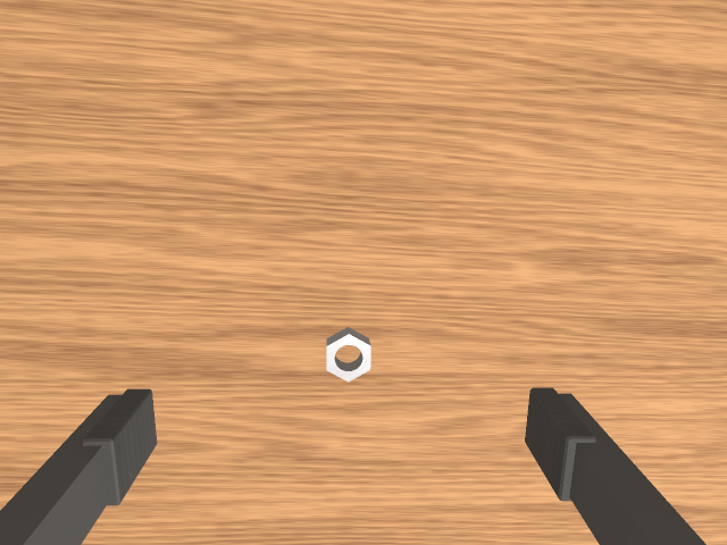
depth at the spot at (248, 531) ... 249 mm
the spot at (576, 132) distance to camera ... 221 mm
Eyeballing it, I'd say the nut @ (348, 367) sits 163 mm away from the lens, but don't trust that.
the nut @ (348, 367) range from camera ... 230 mm
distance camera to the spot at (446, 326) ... 235 mm
